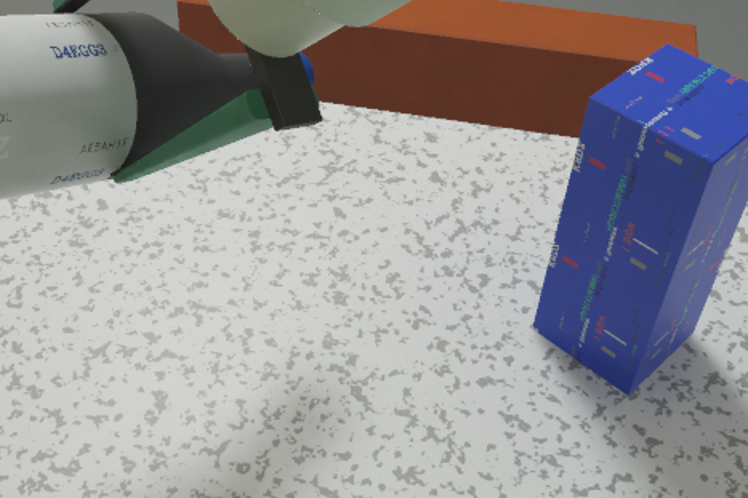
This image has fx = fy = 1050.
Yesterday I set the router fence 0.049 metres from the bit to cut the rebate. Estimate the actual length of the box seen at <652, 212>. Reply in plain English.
About 0.19 metres, I think.

